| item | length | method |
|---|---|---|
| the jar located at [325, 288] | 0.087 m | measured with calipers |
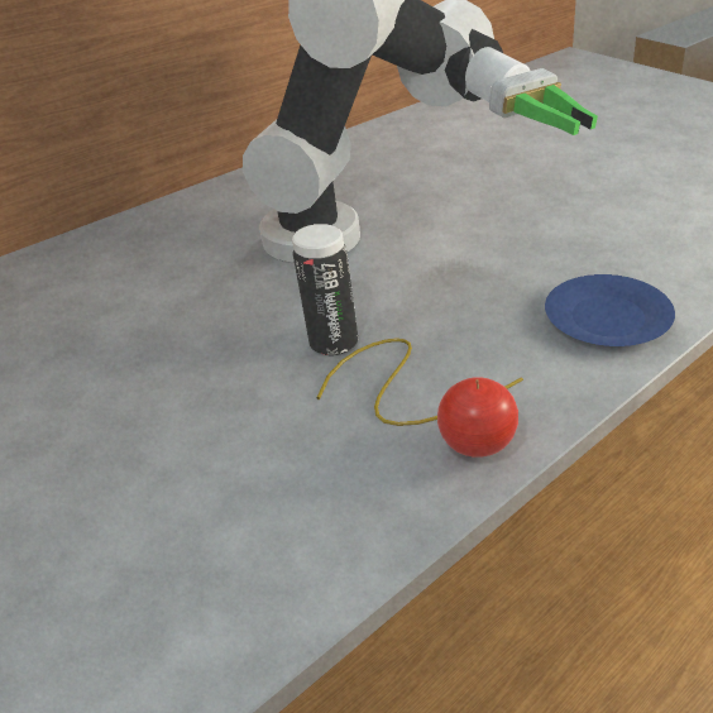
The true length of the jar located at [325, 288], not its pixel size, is 0.087 m.
